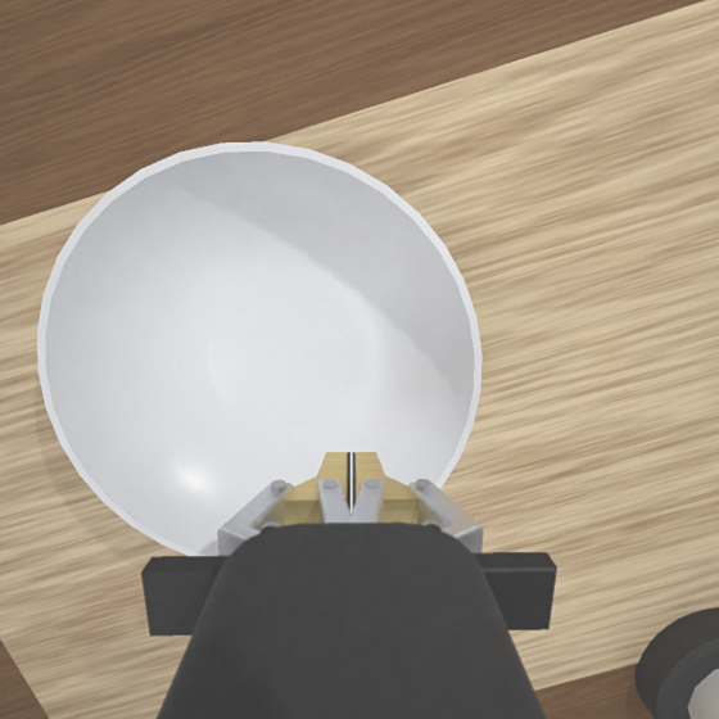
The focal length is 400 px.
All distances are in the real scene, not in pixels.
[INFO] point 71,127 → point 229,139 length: 68 mm
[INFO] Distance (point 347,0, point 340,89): 33 mm
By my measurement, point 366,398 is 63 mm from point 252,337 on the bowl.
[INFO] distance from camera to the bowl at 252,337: 192 mm
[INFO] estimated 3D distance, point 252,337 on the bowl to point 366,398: 63 mm
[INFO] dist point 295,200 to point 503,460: 165 mm
